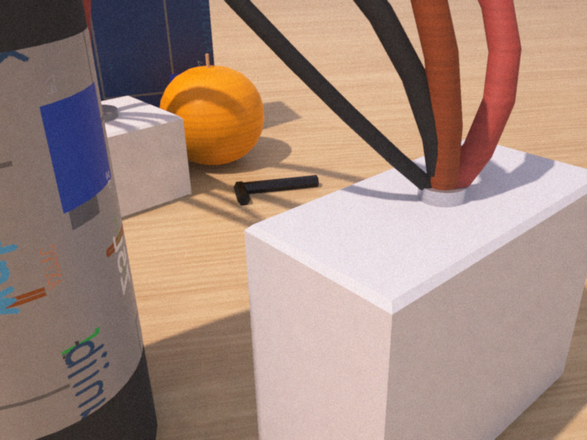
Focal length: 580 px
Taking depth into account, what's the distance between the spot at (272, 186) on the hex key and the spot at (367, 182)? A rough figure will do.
They're about 22cm apart.
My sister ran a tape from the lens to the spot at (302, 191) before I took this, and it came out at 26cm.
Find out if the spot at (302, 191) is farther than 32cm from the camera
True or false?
false
